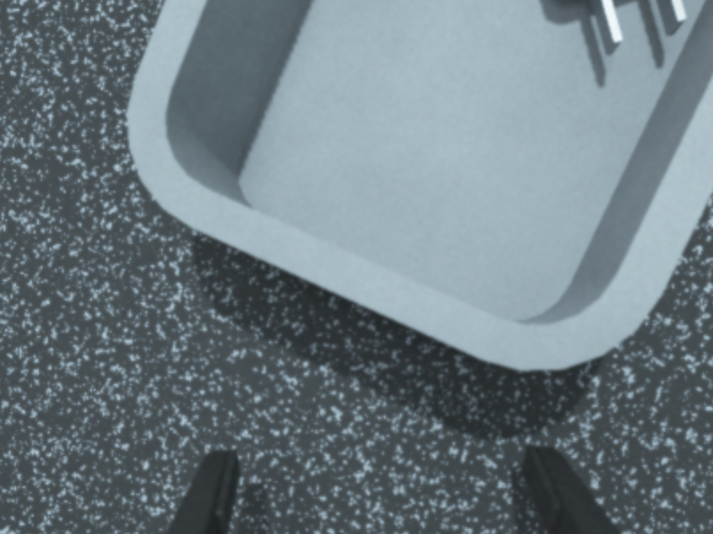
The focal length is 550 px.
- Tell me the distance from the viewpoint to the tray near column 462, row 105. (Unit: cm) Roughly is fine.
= 14
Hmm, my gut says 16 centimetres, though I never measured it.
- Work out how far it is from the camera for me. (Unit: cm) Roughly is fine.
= 14
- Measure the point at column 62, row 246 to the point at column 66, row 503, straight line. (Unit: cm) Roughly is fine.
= 7
